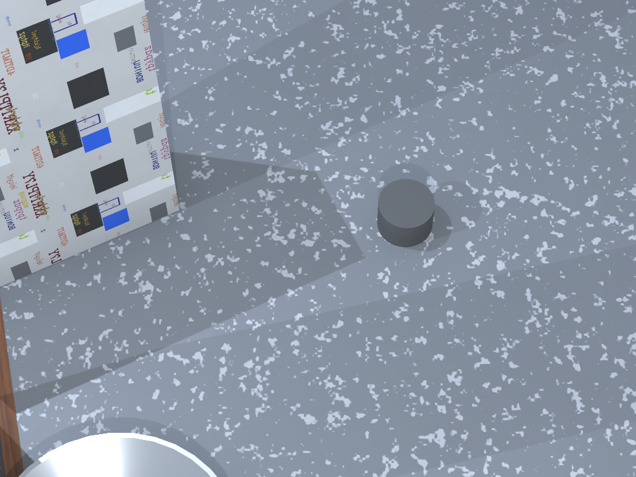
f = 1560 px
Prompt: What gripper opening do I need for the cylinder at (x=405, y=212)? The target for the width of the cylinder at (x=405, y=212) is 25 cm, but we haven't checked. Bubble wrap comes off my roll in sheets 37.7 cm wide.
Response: 3.6 cm

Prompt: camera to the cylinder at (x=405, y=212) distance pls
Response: 101 cm

